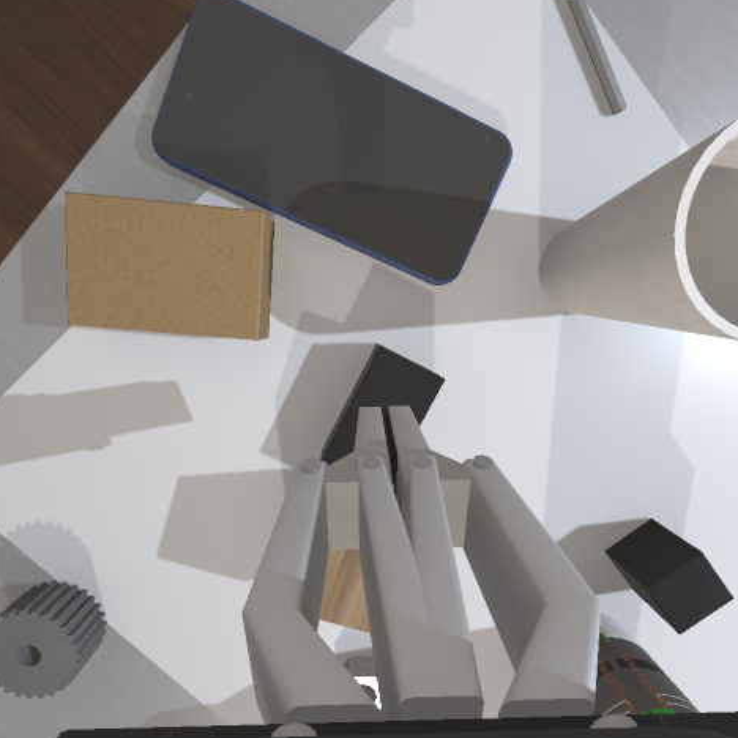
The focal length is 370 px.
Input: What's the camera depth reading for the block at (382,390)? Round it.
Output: 0.18 metres
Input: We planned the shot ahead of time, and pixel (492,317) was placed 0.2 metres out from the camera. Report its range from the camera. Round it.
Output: 0.2 metres
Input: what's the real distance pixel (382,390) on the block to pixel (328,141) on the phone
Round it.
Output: 0.12 metres
